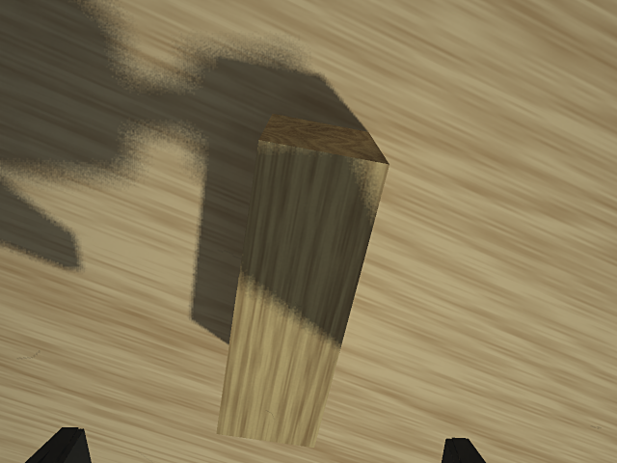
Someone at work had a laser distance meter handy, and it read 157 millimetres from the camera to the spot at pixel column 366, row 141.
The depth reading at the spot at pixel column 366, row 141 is 157 millimetres.
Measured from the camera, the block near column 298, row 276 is 144 millimetres away.
